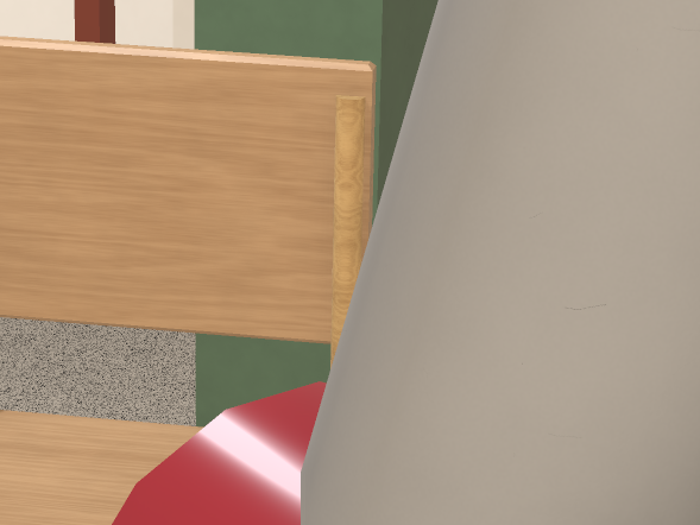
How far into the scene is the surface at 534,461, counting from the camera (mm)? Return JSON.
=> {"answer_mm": 358}
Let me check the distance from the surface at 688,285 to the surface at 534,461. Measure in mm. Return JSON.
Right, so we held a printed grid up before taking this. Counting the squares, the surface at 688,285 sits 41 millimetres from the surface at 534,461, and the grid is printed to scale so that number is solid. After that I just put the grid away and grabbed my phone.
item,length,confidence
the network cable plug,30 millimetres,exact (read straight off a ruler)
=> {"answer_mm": 41}
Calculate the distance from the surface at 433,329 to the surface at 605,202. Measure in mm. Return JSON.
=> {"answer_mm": 39}
